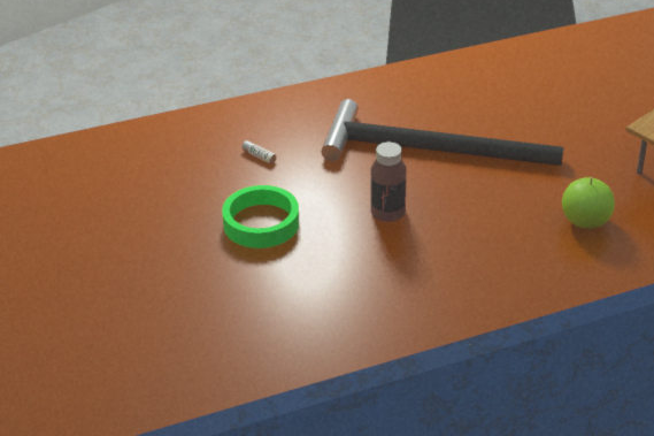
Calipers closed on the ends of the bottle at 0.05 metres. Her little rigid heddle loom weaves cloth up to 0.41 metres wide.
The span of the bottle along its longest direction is 0.05 metres.
